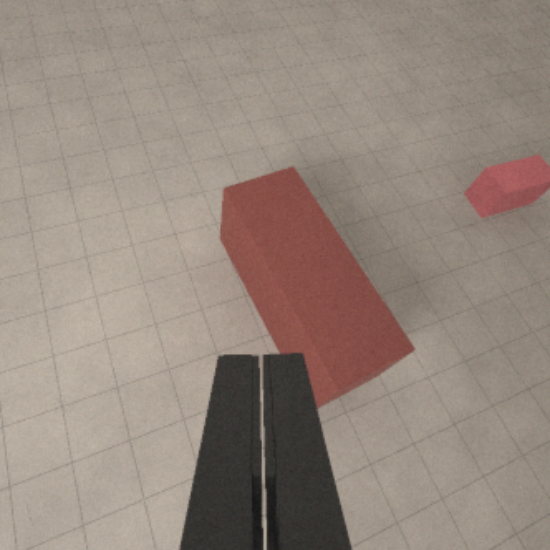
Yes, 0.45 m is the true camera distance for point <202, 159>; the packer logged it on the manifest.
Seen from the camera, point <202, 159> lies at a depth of 0.45 m.
